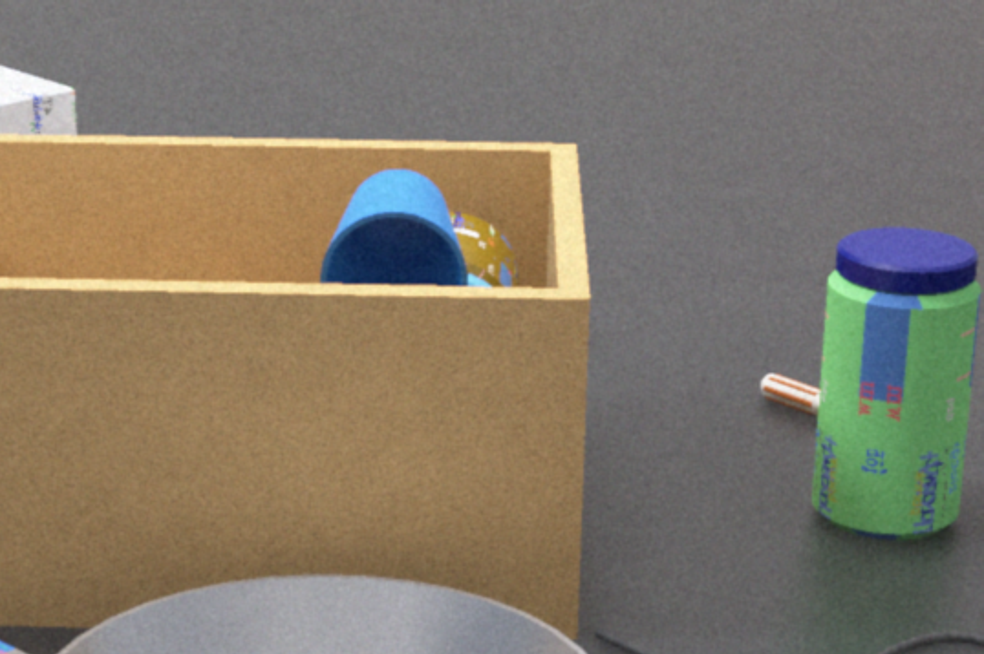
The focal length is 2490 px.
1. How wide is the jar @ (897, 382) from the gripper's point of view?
about 0.07 meters
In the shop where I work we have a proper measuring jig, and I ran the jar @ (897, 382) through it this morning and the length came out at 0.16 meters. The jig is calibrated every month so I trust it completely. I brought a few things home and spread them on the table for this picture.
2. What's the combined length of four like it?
0.64 meters
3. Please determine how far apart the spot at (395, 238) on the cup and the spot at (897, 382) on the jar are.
about 0.26 meters
